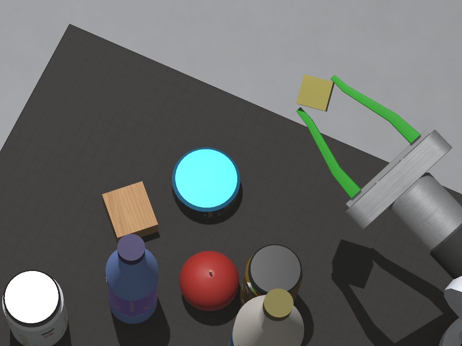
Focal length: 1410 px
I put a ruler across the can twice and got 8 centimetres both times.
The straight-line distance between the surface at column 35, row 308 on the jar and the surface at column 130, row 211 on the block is 19 centimetres.
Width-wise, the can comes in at 8 centimetres.
